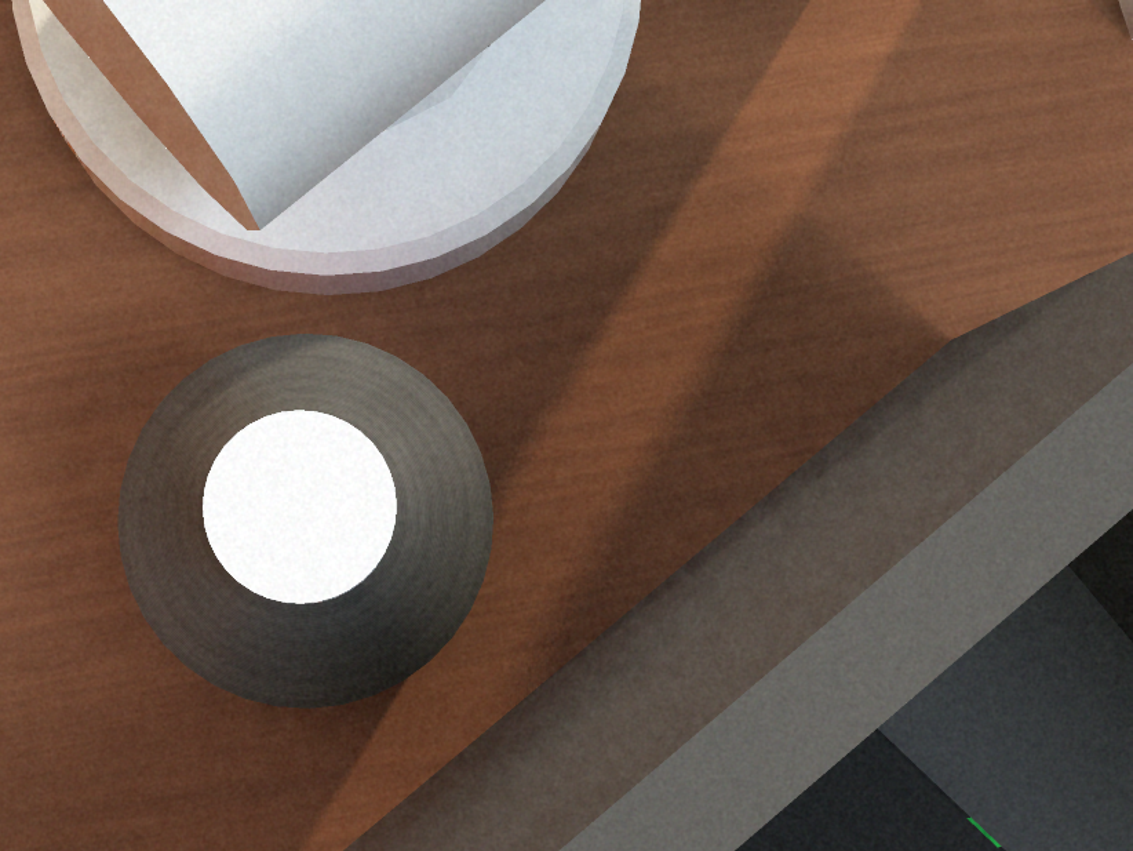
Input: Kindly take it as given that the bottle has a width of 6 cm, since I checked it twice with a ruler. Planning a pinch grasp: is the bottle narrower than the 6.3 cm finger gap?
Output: yes
